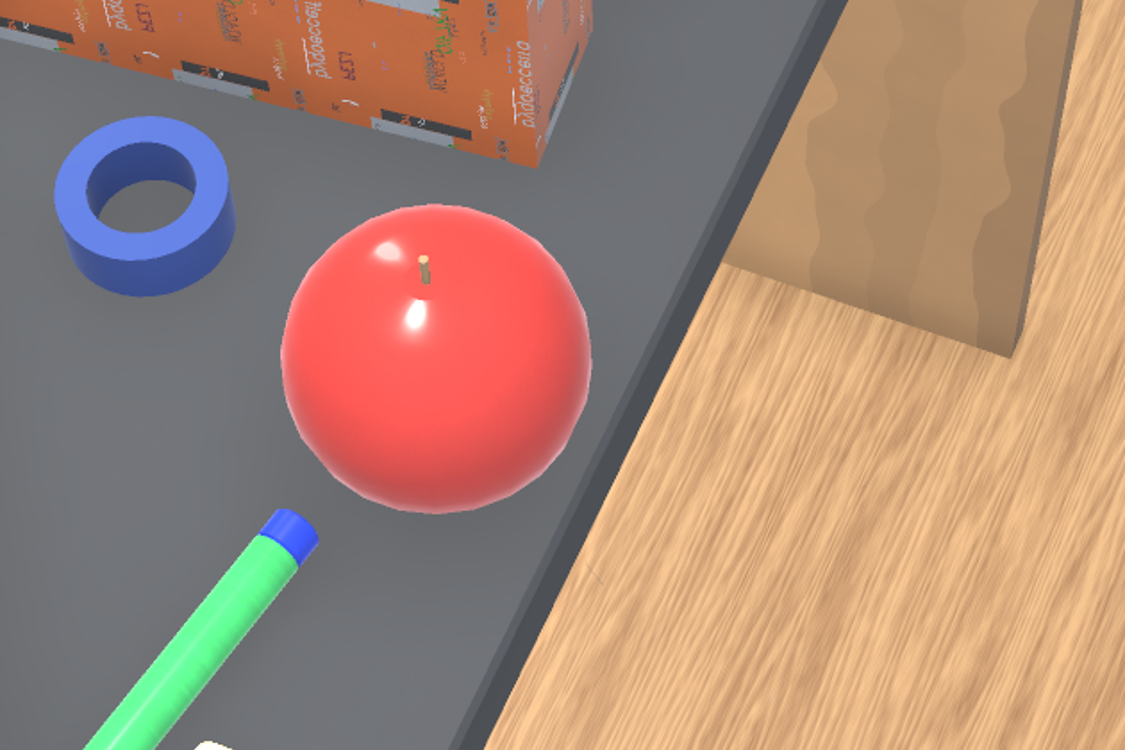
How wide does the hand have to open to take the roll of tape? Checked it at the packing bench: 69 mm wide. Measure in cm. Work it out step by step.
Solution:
Real span = 6.9 cm, as given
So the width is 6.9 cm.
